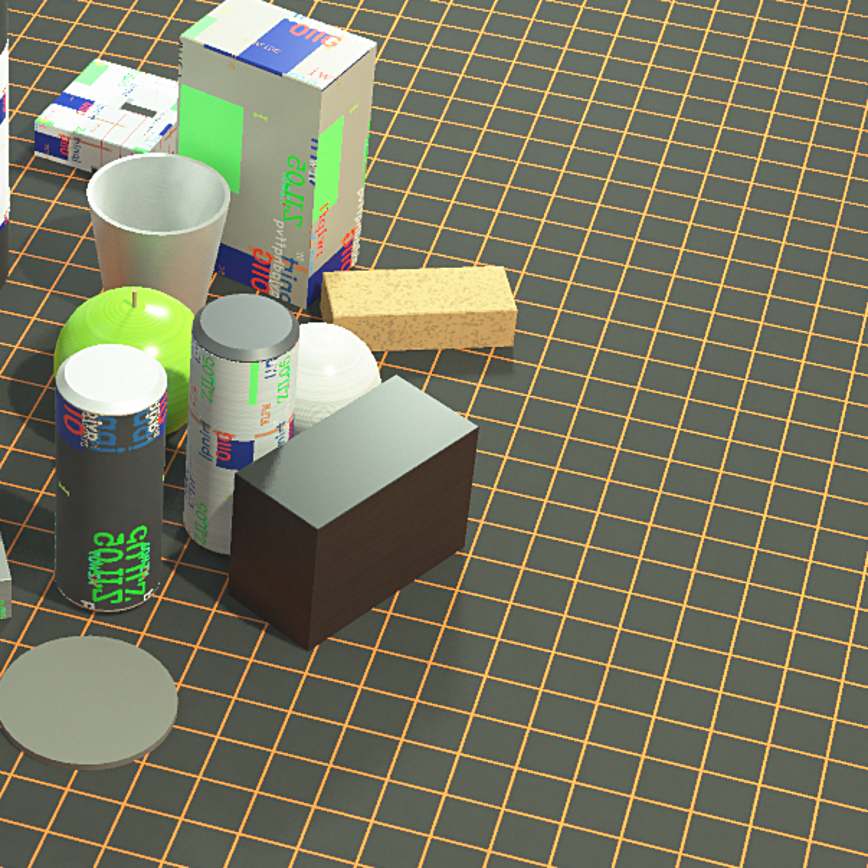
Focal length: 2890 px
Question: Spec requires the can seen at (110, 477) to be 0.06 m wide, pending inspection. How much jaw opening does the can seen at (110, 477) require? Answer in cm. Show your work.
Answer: Distance from the camera ≈ 139.4 cm
Endpoints: (54, 476), (162, 478)
Size in pixels = √((162 - 54)² + (478 - 476)²) = 108 px
Physical size = distance from the camera × size in pixels / focal length = 139.4 × 108 / 2890 = 5.2 cm
